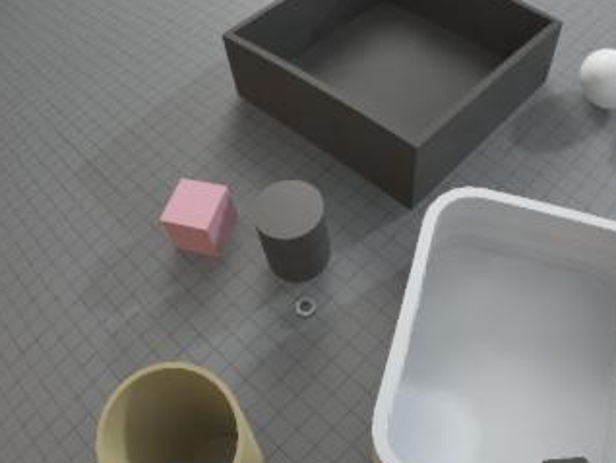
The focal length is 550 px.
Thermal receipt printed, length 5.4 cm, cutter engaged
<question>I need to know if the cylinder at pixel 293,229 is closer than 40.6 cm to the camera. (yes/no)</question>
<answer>yes</answer>
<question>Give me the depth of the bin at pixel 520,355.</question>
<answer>34.1 cm</answer>
